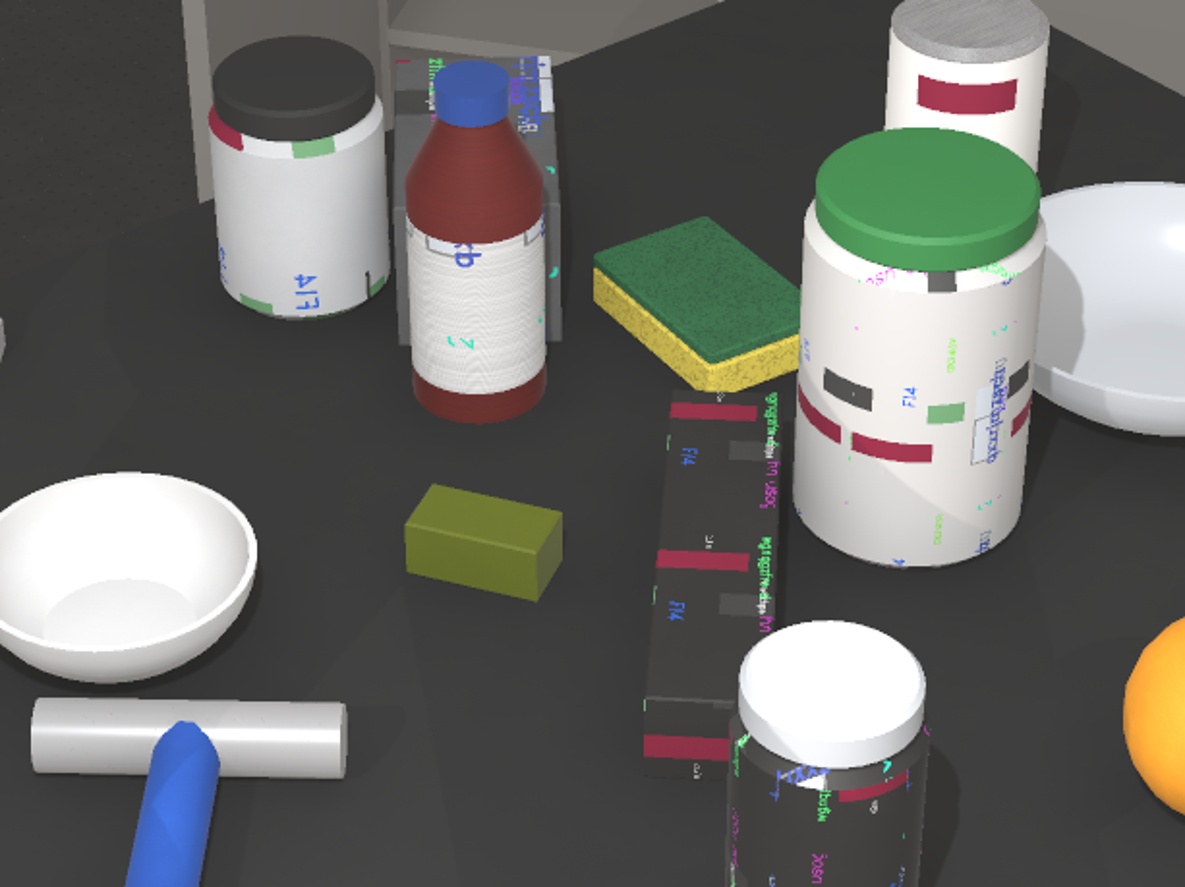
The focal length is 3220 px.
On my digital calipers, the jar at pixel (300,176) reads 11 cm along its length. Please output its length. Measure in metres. 0.11 meters
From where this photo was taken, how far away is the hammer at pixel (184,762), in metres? around 1.025 meters
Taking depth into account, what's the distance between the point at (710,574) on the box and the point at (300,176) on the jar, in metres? around 0.253 meters
